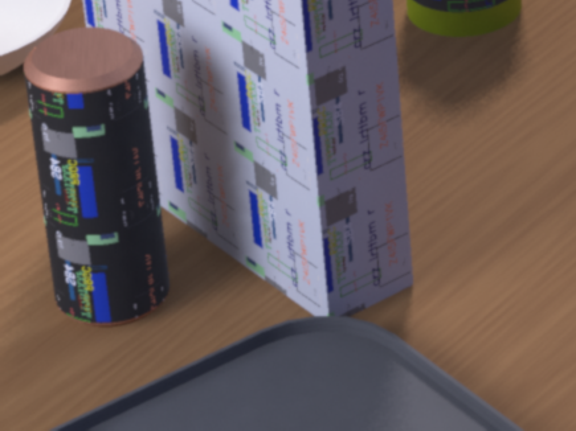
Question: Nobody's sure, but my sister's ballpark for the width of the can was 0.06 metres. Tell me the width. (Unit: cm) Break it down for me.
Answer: Depth ≈ 153.2 cm
Endpoints: (40, 183), (155, 170)
Span in the image = √((155 - 40)² + (183 - 170)²) = 116 px
Focal length ≈ 3400 px
Real span = depth × span in the image / focal length = 153.2 × 116 / 3400 = 5.2 cm
